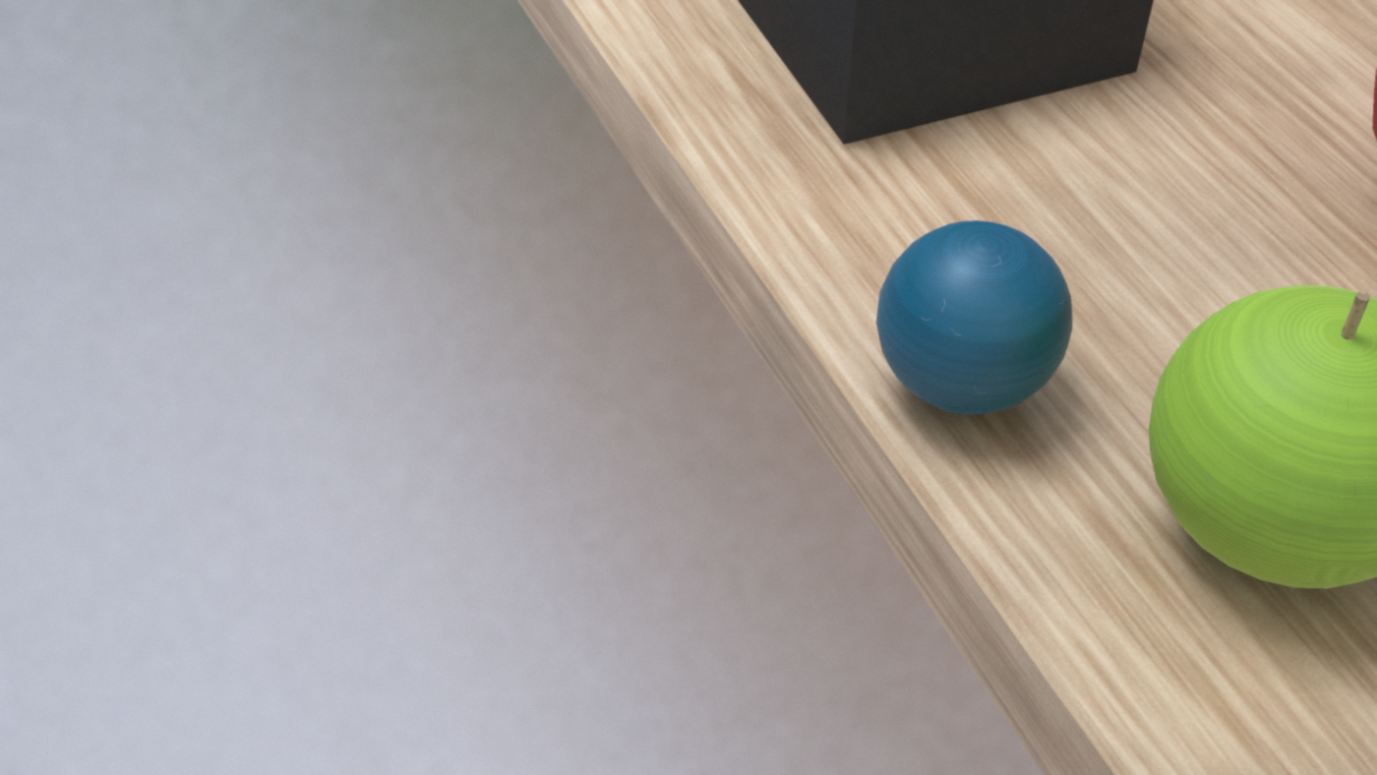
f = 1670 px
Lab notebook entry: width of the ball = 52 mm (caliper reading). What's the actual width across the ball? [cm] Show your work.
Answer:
True size = 5.2 cm, as given
No estimate is needed, so the answer is 5.2 cm.
